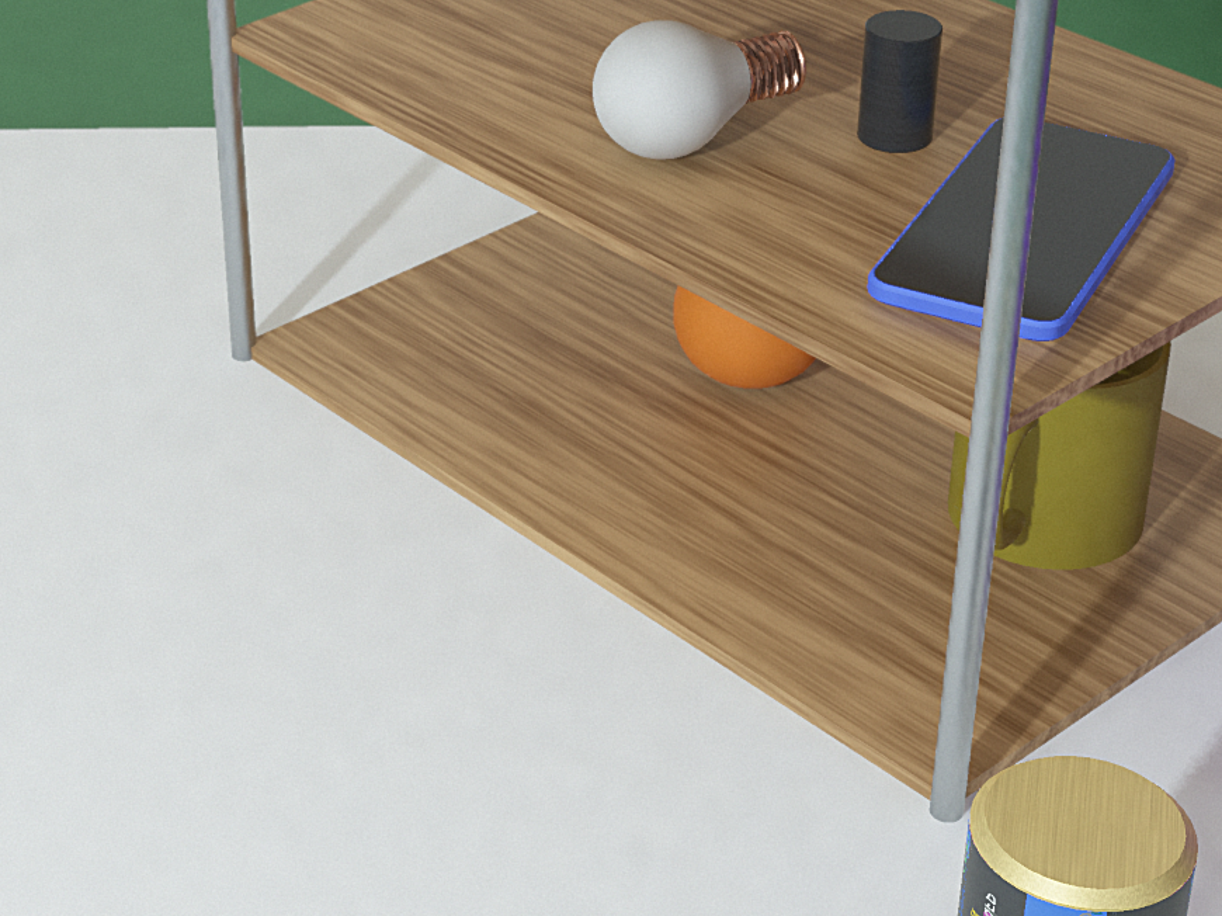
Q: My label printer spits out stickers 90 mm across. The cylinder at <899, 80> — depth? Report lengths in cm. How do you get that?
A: Real size ≈ 5.6 cm
Endpoints: (894, 152), (905, 10)
Size in the image = √((905 - 894)² + (152 - 10)²) = 142 px
Focal length ≈ 2590 px
Distance = focal length × real size / size in the image = 2590 × 5.6 / 142 = 102.1 cm
